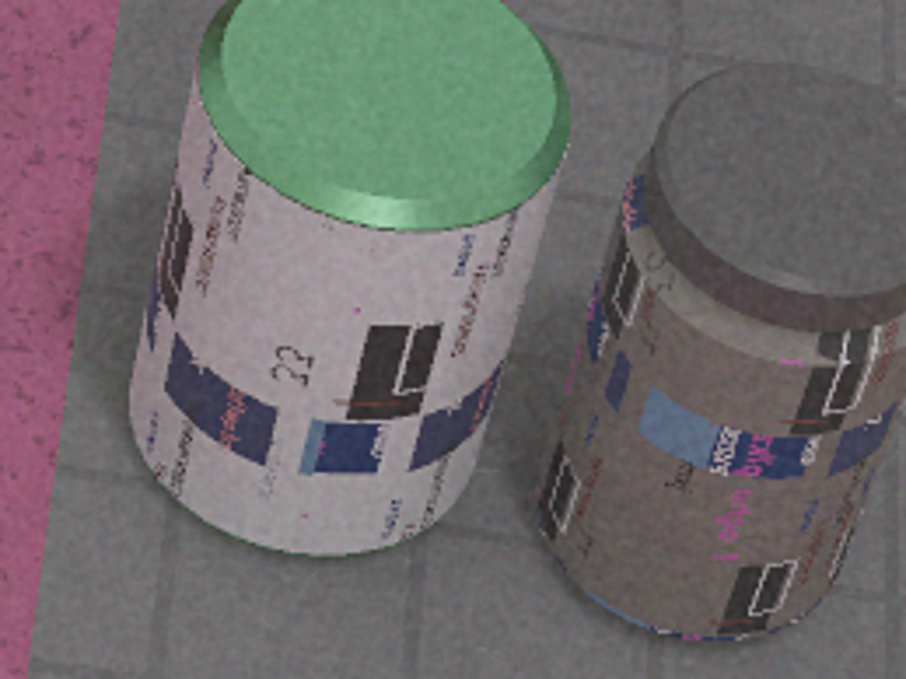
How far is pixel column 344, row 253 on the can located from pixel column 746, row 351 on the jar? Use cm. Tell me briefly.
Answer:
approx 8 cm
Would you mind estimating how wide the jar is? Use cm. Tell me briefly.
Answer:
That'd be about 6.5 cm.
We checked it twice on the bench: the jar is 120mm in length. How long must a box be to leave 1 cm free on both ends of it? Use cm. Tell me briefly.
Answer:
That comes to 14 cm.
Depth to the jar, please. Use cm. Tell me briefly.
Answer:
Depth: 92.6 cm.
